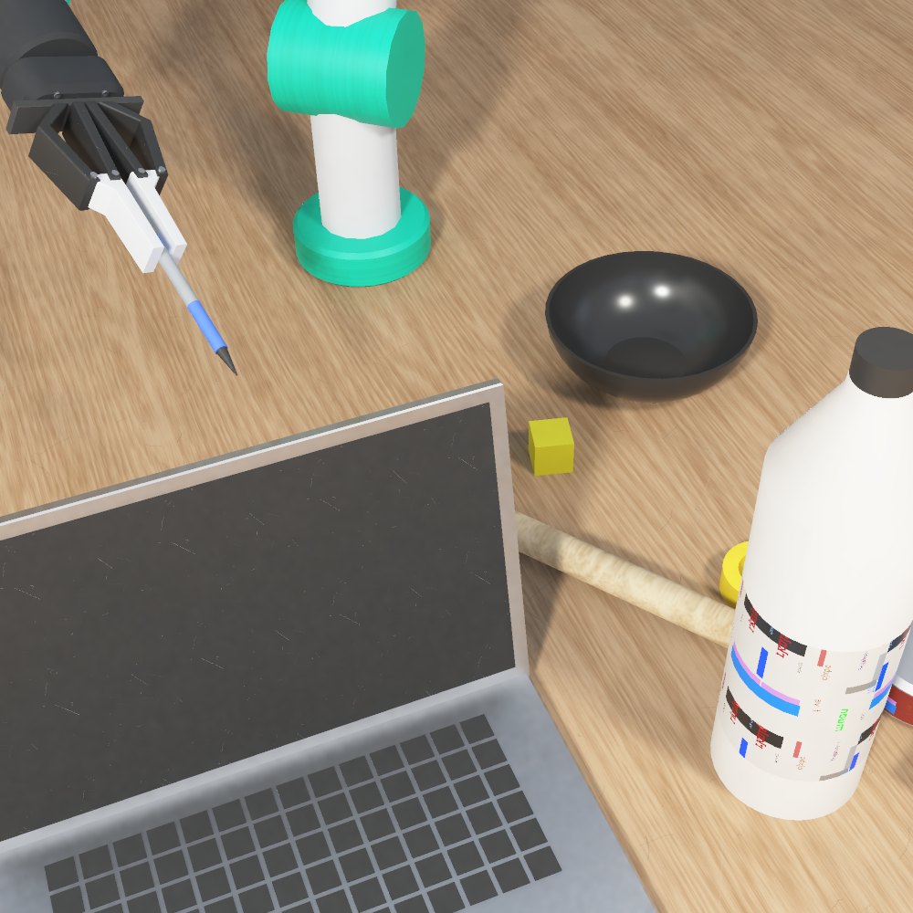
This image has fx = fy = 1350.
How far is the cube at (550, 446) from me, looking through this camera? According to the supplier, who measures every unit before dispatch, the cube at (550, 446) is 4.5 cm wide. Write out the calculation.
Real span ≈ 4.5 cm (your figure)
Edges: (528, 448), (574, 444)
Span in the image = √((574 - 528)² + (448 - 444)²) = 46 px
Depth = focal length × real span / span in the image = 1350 × 4.5 / 46 = 132.1 cm
